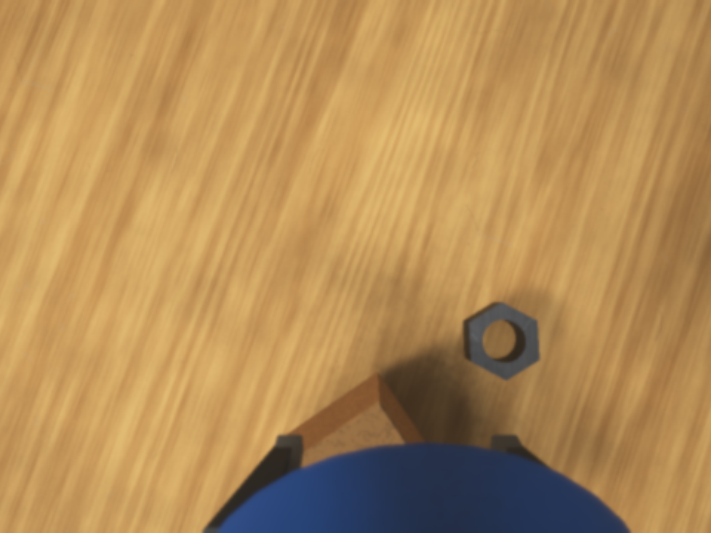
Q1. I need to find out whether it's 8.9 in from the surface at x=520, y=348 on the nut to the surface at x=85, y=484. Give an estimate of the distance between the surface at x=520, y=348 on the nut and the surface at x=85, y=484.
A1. about 9.2 in

